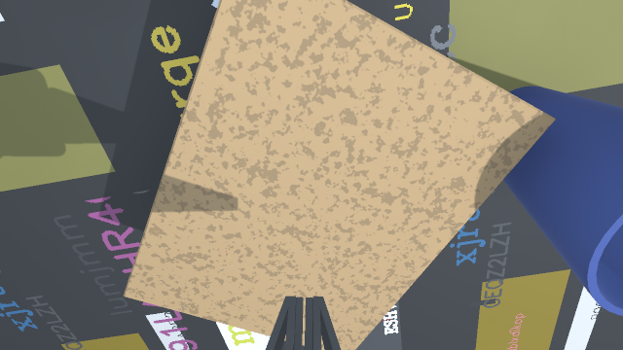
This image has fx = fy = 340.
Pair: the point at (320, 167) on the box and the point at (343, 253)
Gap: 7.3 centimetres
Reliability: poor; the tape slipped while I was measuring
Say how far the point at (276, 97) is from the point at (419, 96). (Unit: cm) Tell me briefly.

About 5.2 centimeters, straight-line.

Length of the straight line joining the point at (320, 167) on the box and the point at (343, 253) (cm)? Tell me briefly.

Looks like 4.8 centimeters.

